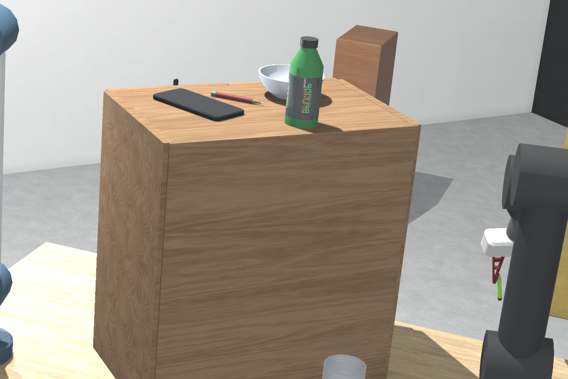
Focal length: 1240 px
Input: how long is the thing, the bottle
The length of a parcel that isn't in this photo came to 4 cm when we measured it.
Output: Roughly 15 cm at its longest.
